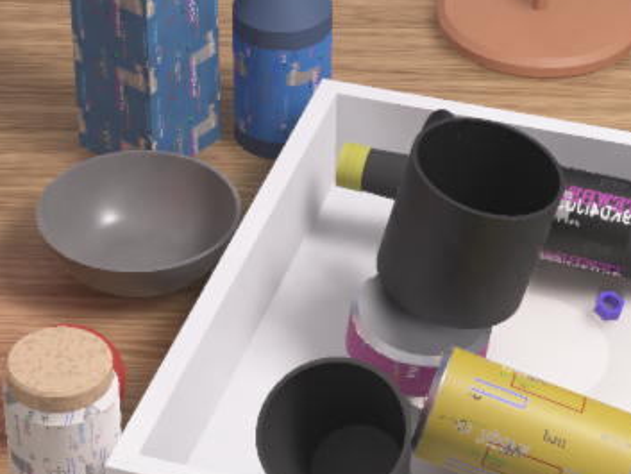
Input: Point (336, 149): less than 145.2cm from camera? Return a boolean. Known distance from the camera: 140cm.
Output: true
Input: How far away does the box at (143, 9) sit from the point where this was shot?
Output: Depth: 133.8cm.
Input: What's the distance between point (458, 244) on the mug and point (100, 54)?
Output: I get 31.7cm.
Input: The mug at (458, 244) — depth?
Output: That's 118.1cm.
